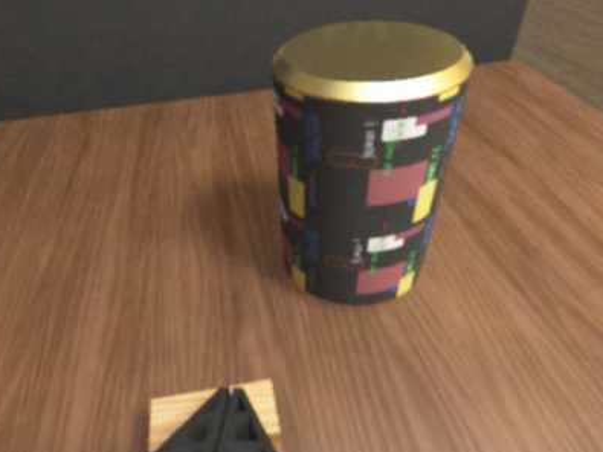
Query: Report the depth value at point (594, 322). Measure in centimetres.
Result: 20.6
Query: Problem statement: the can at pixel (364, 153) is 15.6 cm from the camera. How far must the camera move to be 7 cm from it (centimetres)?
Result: 8.6
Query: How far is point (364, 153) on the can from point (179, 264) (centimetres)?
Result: 13.1
